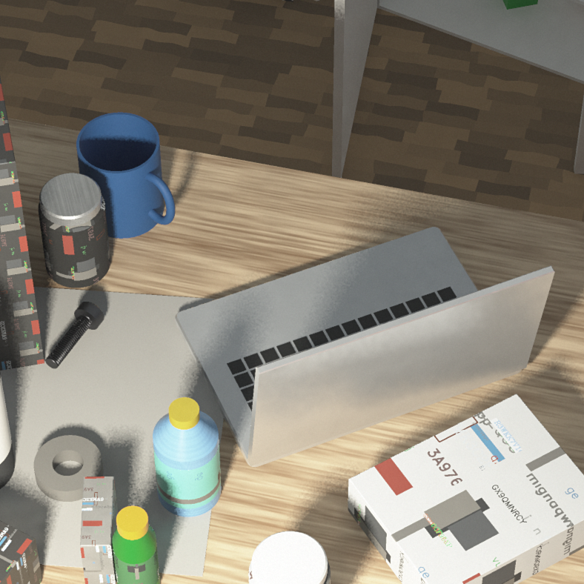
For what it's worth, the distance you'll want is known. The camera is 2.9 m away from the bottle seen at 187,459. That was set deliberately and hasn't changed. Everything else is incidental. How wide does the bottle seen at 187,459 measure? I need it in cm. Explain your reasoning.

Depth = 290.0 cm (from the question)
Edge pixels: (154, 459), (218, 454)
Size in pixels = sqrt((218 - 154)^2 + (459 - 454)^2) = 64 px
Focal length: about 2280 px
True size = depth * size in pixels / focal length = 290.0 * 64 / 2280 = 8.1 cm
